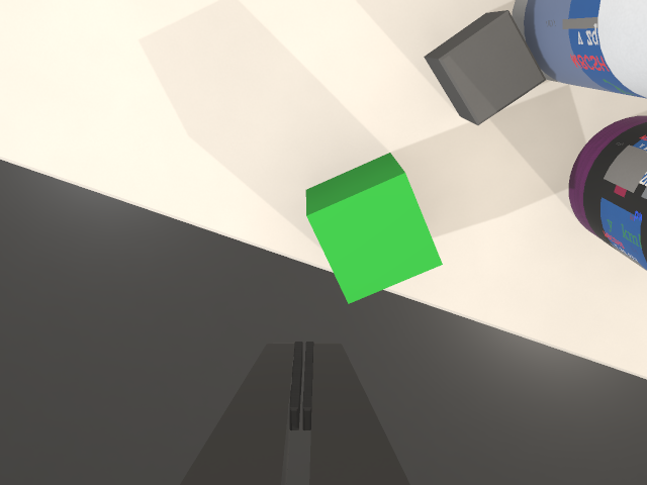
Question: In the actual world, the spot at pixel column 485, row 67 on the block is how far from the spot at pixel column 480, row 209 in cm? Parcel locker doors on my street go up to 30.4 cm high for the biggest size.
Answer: 7.1 cm.

